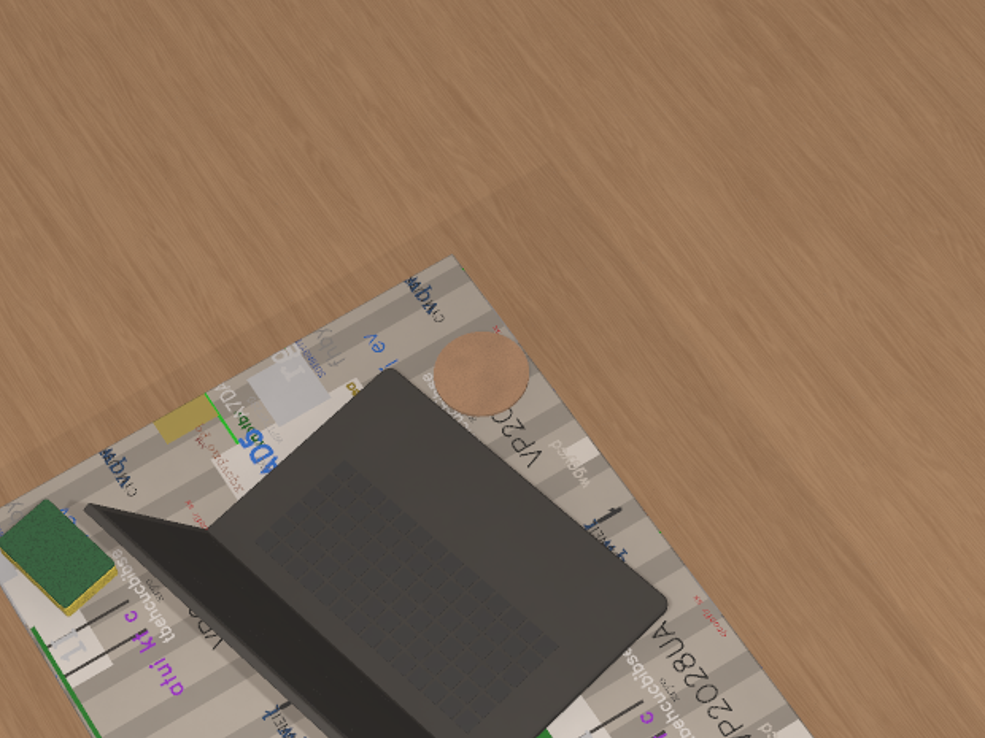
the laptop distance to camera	233 cm.
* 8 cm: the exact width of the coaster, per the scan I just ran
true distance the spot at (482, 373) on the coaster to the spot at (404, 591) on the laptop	22 cm.
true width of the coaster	8 cm.
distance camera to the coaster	230 cm.
